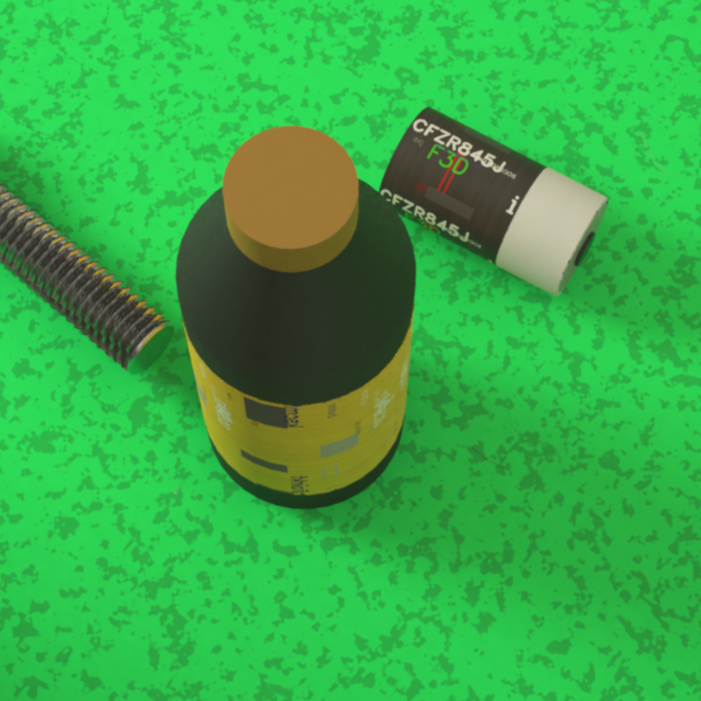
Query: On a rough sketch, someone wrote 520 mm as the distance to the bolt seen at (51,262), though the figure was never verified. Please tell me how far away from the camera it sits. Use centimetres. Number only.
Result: 55.4
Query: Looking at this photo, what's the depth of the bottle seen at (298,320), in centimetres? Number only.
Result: 43.9
